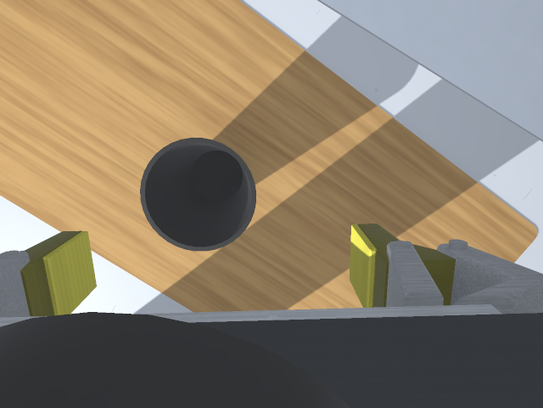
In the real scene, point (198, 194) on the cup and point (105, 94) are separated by 11.2 centimeters, point to point.
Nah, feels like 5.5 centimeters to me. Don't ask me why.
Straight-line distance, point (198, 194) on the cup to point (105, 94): 11.2 centimeters.
